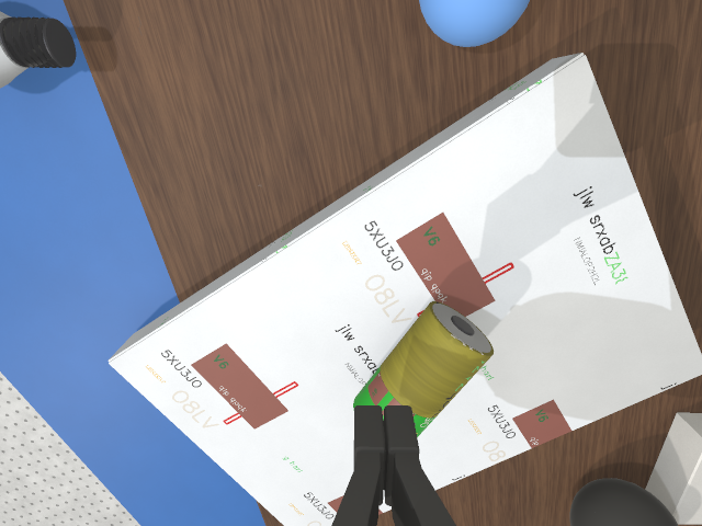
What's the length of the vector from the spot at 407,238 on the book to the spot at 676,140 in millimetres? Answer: Approximately 131 mm
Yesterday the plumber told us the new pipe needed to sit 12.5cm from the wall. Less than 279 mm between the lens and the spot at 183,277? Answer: Yep
